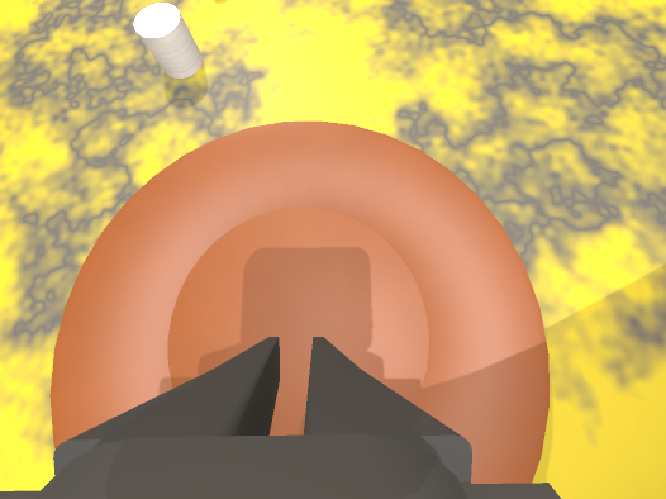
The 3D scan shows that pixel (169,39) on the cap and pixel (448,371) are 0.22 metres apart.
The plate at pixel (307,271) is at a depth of 0.158 metres.
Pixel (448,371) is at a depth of 0.142 metres.
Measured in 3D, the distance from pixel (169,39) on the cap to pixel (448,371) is 0.22 metres.
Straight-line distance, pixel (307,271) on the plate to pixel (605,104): 0.191 metres.
